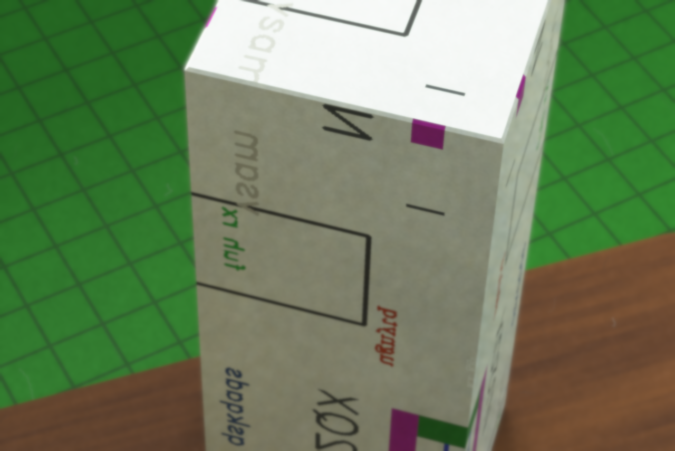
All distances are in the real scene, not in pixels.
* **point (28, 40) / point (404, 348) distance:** 0.299 m
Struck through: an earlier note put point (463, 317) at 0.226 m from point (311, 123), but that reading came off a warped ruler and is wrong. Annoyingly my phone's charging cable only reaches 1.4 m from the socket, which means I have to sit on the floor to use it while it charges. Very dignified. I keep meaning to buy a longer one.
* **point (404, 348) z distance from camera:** 0.495 m
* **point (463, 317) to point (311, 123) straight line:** 0.07 m
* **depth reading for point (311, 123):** 0.442 m
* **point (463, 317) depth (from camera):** 0.478 m
